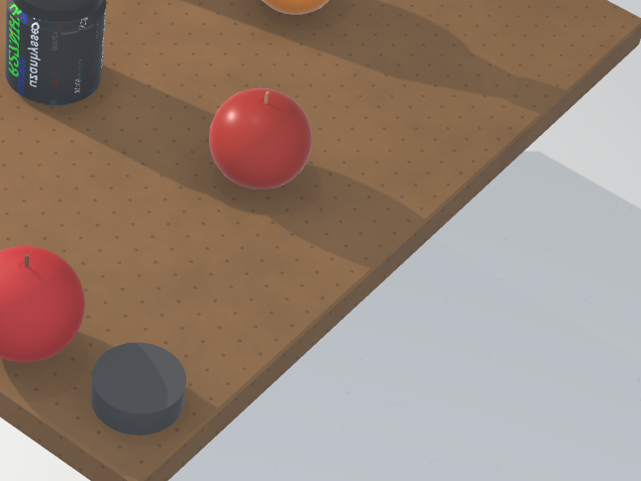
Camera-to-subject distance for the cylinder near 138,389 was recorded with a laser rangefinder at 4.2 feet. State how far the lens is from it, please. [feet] 4.2 feet
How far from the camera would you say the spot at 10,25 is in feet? 4.8 feet
